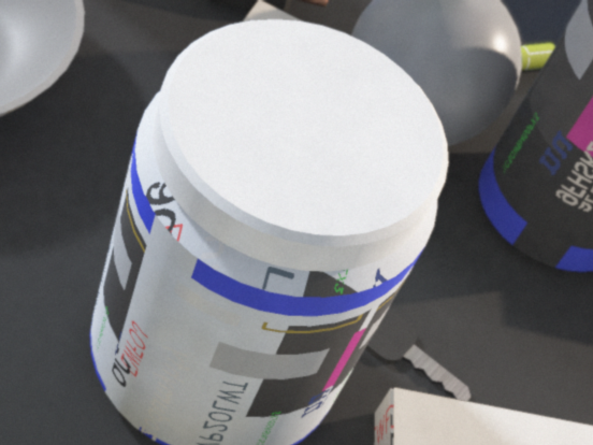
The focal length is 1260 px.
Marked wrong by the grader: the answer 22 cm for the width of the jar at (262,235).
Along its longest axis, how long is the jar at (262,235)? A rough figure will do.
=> 14 cm or so.
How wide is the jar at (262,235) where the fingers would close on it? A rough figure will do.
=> Somewhere near 8 cm.
